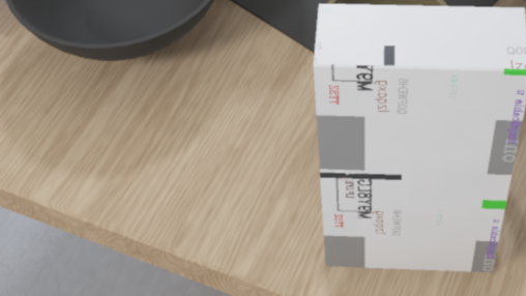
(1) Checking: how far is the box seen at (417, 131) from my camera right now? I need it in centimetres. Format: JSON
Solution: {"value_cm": 43}
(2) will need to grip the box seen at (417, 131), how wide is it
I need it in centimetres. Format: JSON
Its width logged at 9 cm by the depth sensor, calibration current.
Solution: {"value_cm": 9}
